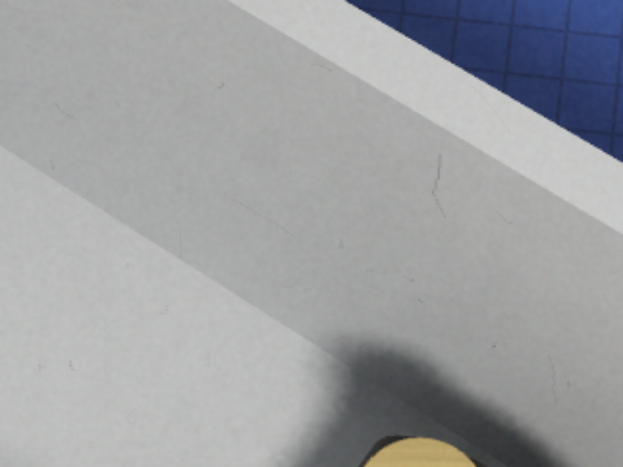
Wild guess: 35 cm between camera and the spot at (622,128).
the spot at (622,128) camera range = 45.8 cm
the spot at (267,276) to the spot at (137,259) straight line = 3.6 cm
